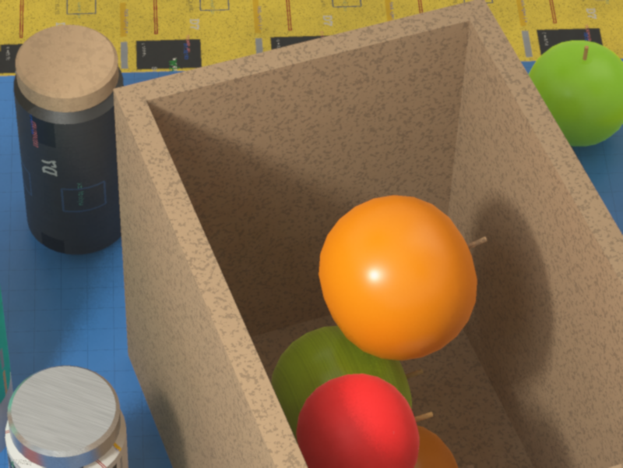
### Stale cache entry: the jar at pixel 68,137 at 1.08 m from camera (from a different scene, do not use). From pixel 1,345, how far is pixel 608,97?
~0.41 m

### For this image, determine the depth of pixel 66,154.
~1.29 m

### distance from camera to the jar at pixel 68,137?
~1.28 m

